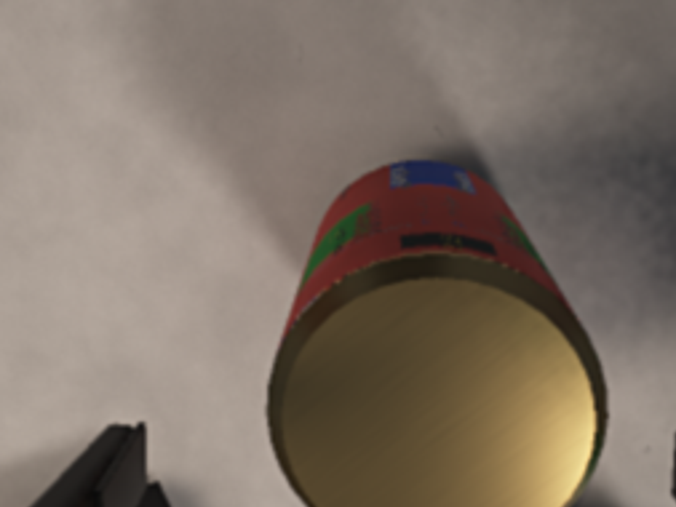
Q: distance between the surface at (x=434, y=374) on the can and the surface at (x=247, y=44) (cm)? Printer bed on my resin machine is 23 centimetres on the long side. 14
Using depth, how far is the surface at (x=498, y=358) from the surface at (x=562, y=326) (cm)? 1.5
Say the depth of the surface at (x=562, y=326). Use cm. 15.8
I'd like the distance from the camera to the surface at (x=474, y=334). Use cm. 15.9
